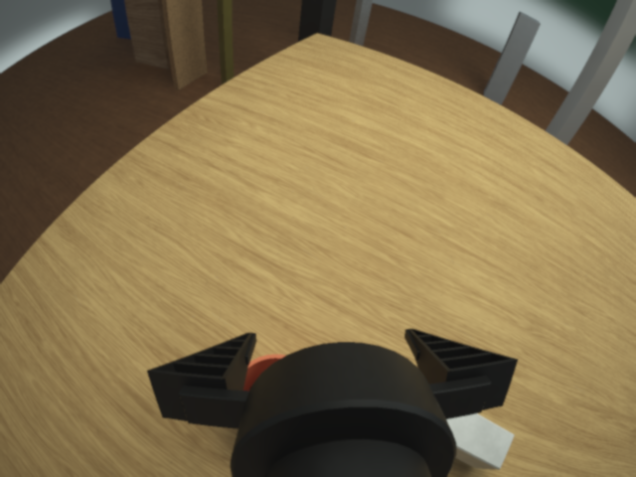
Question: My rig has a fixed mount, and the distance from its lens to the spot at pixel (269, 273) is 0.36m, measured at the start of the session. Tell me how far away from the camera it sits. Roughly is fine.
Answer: 0.36m.

